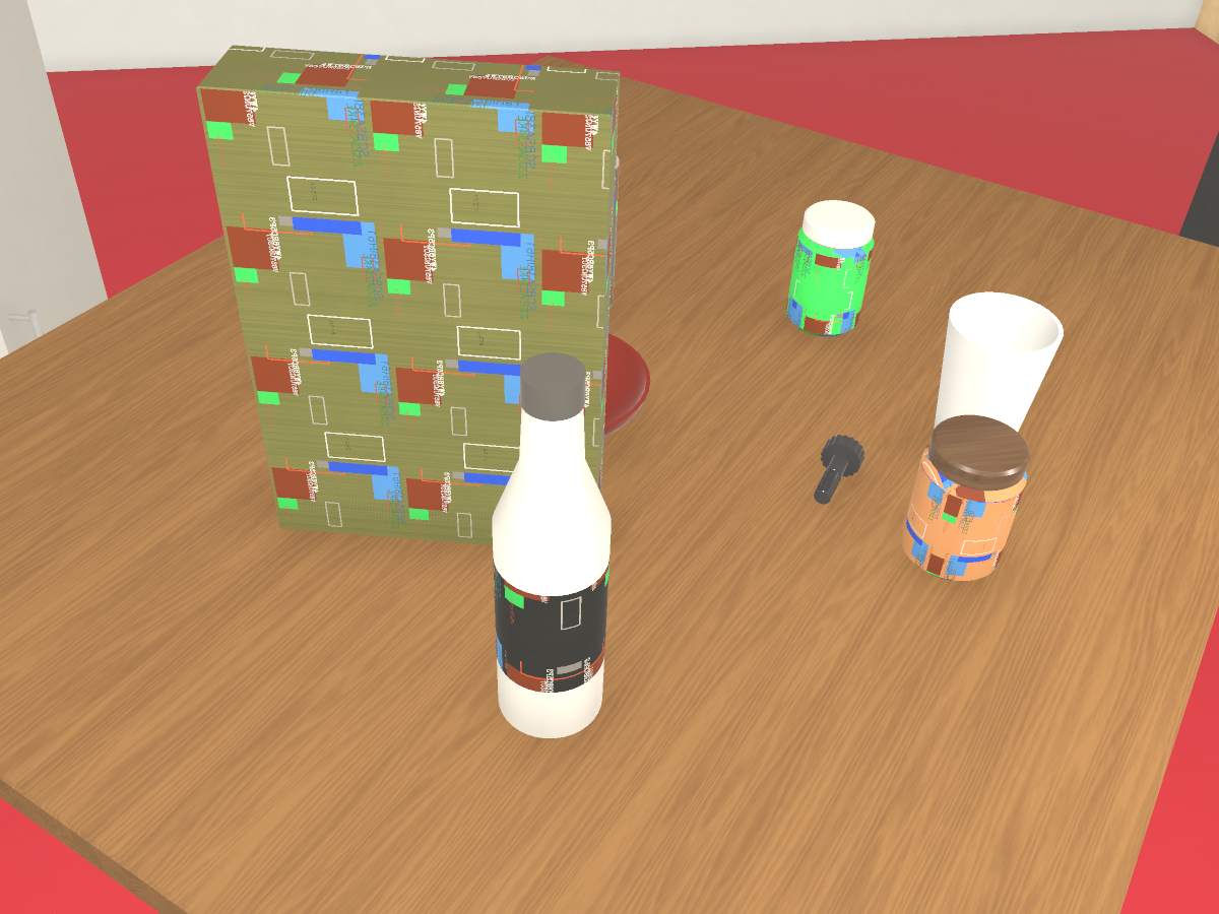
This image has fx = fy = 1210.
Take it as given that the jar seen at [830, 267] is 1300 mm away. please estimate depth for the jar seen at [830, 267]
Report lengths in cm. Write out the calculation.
Distance from the camera ≈ 130.0 cm (from the question)
So the depth is 130.0 cm.
